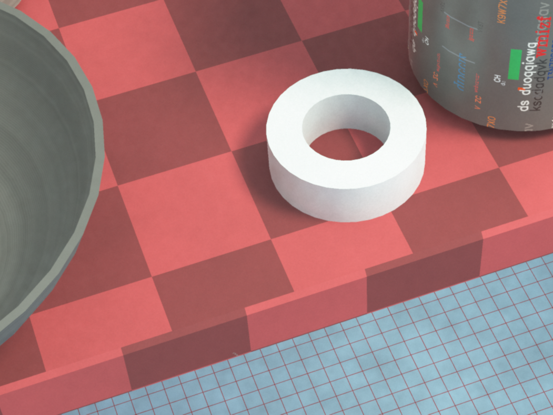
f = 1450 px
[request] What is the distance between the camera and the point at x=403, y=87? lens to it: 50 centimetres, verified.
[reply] 50 centimetres
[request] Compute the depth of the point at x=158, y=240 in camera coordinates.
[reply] 48.7 centimetres
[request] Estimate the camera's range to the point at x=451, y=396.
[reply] 146.5 centimetres
